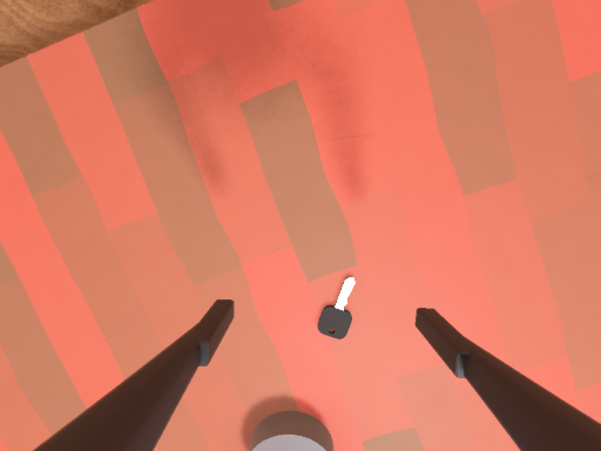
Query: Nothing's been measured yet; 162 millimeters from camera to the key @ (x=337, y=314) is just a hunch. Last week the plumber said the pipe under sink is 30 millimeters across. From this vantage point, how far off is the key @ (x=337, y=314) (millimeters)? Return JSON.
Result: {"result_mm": 183}
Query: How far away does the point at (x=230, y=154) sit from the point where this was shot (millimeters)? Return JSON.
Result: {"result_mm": 173}
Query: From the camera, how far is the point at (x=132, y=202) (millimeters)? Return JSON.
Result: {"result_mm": 180}
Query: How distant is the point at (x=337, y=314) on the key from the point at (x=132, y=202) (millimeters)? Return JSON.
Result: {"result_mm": 150}
